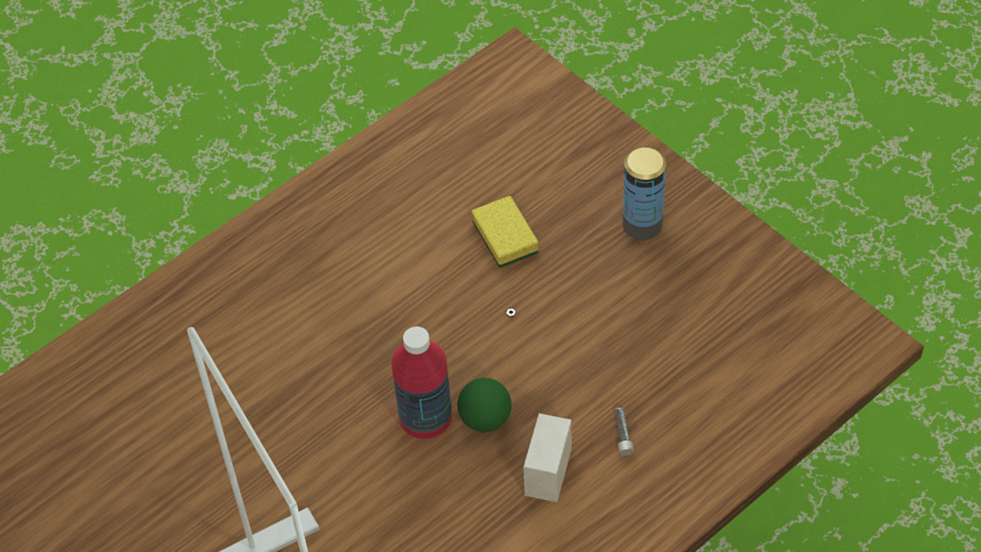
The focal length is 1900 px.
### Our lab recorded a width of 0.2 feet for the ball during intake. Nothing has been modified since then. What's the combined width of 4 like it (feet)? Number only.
0.8

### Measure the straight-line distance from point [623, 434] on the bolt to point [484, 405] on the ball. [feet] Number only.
0.5

